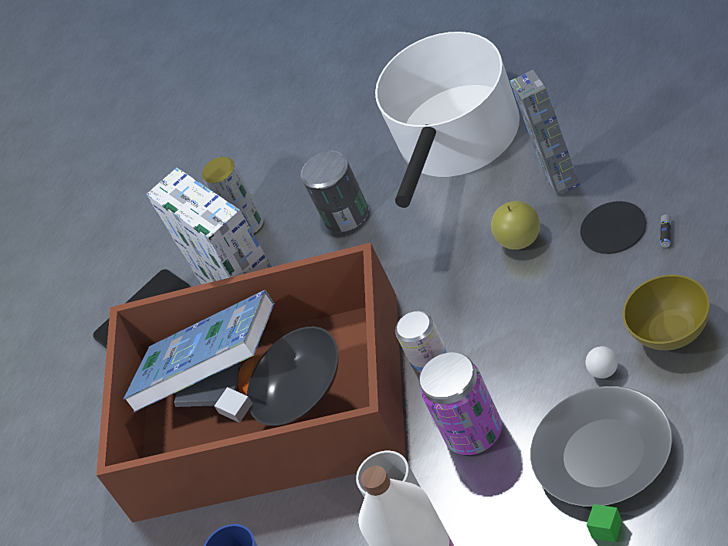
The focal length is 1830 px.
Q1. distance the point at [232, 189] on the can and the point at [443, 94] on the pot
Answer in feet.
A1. About 1.3 feet.

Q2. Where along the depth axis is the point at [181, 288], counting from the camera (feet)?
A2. About 9.2 feet.

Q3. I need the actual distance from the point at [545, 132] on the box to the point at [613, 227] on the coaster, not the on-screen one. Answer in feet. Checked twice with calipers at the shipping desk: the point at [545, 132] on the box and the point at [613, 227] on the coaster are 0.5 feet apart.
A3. 0.5 feet.

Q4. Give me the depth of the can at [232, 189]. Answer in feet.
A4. About 8.3 feet.

